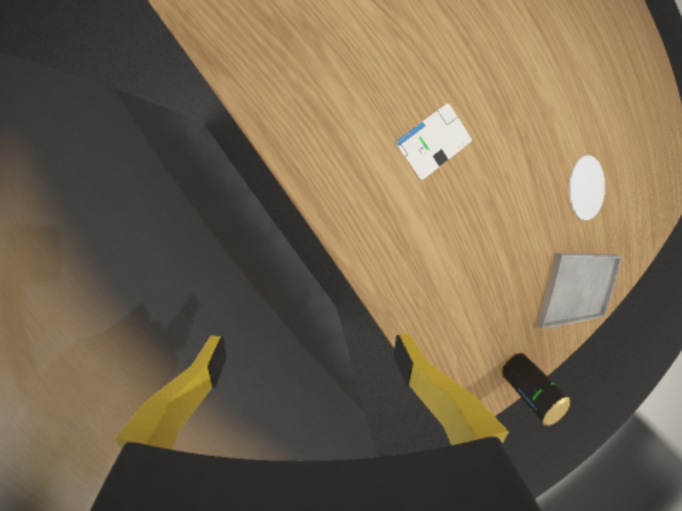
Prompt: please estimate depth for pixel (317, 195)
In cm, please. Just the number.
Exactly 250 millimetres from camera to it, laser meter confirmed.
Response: 25

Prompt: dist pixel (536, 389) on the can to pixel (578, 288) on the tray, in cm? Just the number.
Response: 15.5

